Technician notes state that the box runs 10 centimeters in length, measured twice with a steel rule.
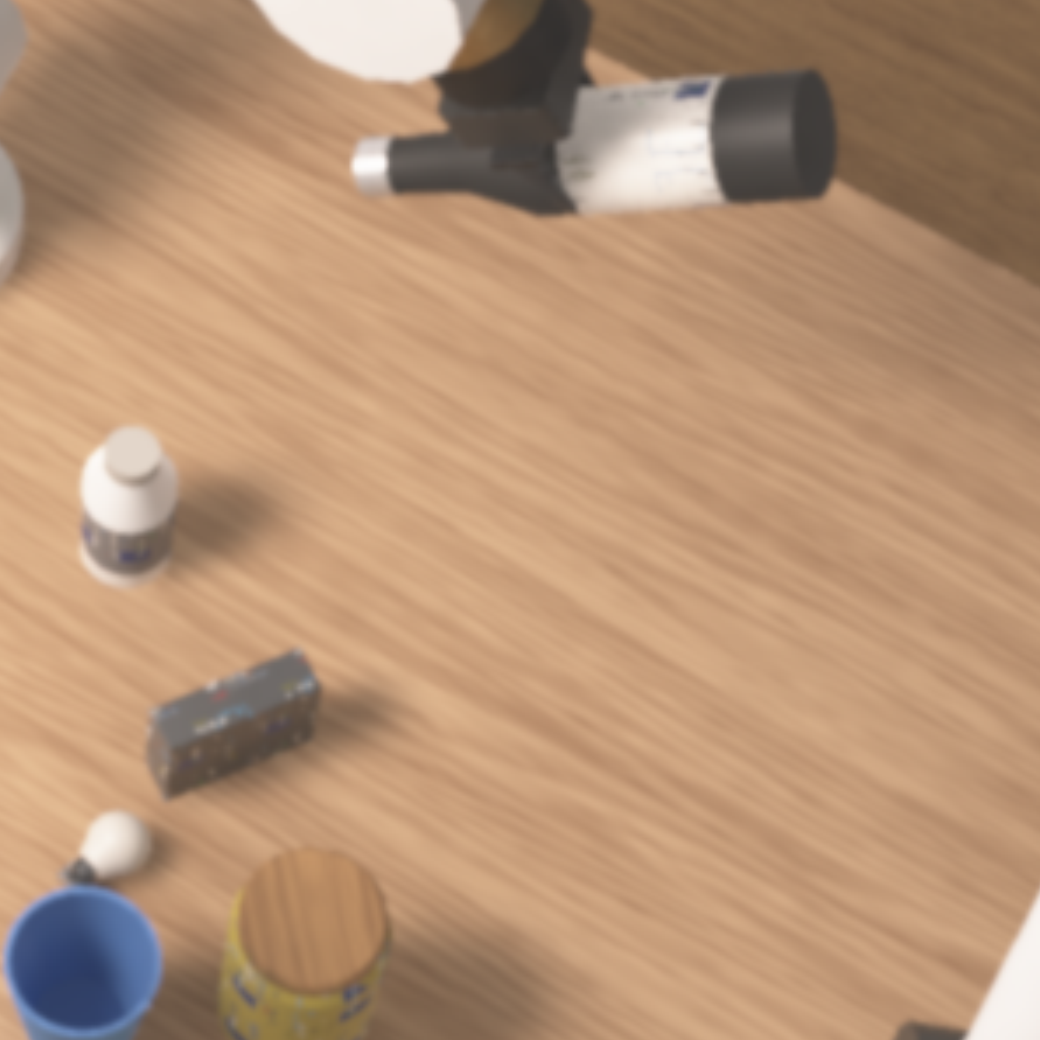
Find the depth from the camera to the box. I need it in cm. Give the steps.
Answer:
Actual span = 10.0 cm (given)
Opposite edges: (145, 761), (319, 687)
Span in pixels = sqrt((319 - 145)**2 + (761 - 687)**2) = 189 px
Focal length ~ 3280 px
Distance = focal length * actual span / span in pixels = 3280 * 10.0 / 189 = 173.5 cm
